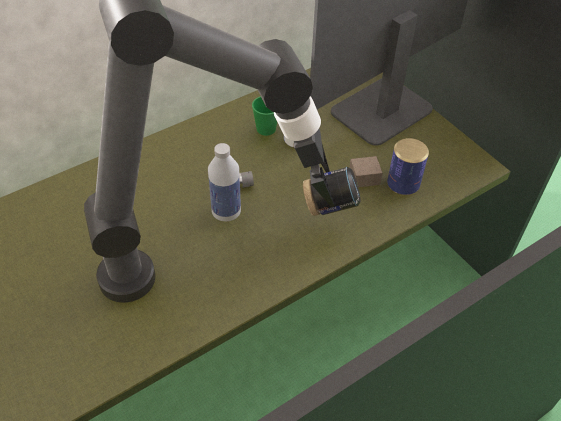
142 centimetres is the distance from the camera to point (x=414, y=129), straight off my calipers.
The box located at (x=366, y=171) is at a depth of 129 centimetres.
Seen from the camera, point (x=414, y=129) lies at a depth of 142 centimetres.
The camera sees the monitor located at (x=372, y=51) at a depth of 128 centimetres.
